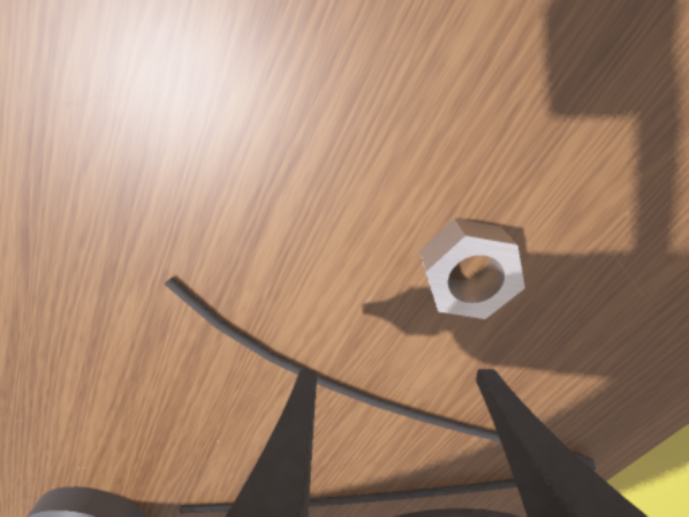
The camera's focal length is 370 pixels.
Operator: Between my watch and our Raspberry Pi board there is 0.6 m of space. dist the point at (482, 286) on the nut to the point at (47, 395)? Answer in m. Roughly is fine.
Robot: around 0.27 m
